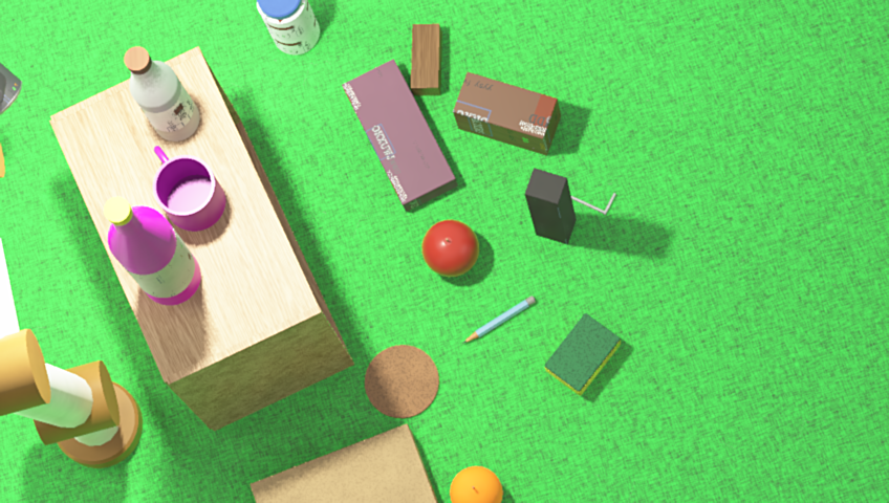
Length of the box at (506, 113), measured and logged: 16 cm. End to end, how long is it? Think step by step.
Physical size ~ 16.0 cm (your figure)
There's nothing to calculate: the length is 16.0 cm.
